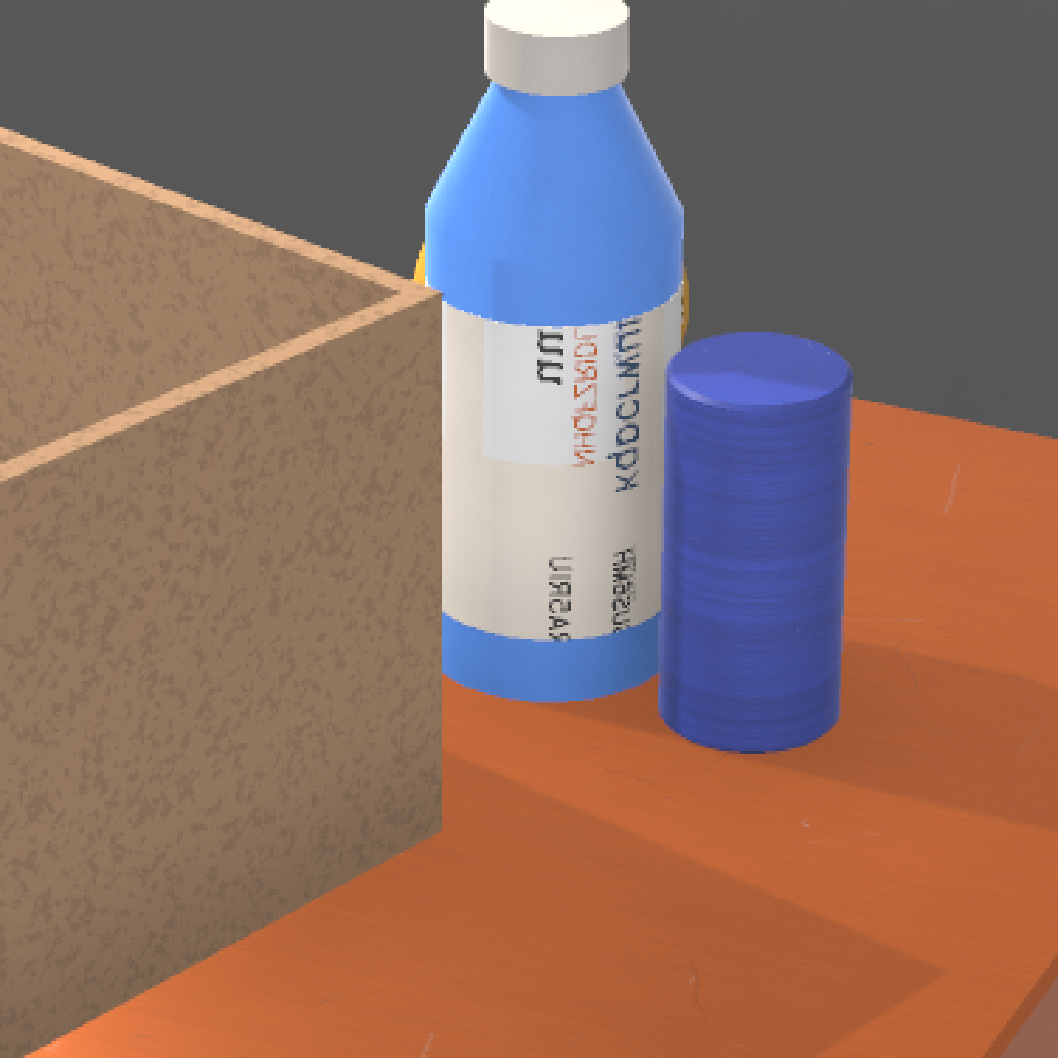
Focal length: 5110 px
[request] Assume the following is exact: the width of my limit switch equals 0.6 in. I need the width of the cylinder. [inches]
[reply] Approx. 1.5 in
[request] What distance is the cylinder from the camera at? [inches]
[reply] Approx. 41.5 in
